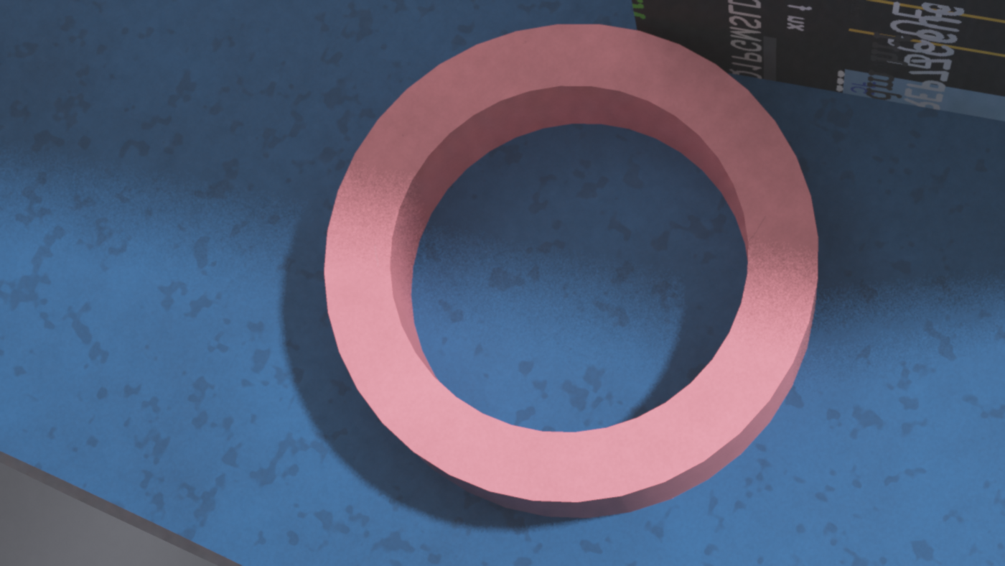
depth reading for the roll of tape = 16 inches.
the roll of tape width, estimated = 4.1 inches.
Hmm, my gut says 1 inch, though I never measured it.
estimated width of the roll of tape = 4.1 inches.
